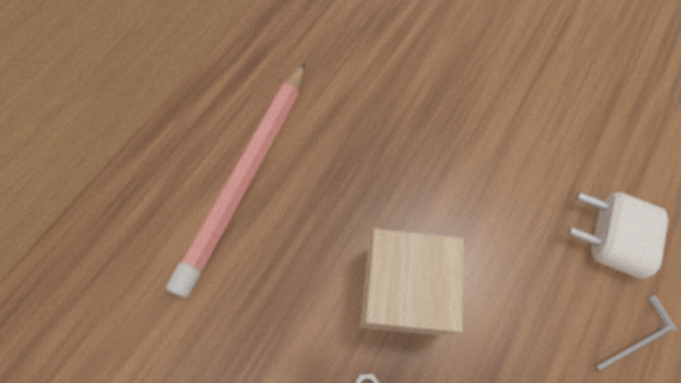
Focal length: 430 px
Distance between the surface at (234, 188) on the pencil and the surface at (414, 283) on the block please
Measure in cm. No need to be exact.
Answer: 9 cm
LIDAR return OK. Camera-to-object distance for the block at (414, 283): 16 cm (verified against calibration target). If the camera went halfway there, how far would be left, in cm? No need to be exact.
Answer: 8 cm
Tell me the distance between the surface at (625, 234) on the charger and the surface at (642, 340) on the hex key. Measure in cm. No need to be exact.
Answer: 5 cm
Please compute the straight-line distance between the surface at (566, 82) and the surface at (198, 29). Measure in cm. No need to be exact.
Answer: 132 cm
